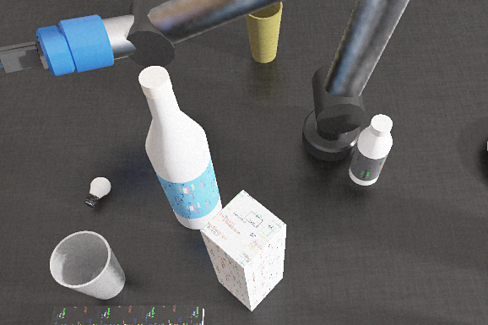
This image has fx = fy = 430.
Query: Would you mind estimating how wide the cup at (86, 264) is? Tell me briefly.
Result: About 101 mm.
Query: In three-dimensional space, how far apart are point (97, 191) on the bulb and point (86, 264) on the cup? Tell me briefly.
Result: Roughly 126 mm.
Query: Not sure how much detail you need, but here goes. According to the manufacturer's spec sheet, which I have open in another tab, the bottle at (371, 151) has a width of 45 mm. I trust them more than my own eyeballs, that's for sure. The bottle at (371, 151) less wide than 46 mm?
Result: Yes
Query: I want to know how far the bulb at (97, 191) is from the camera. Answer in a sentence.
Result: That's 661 mm.
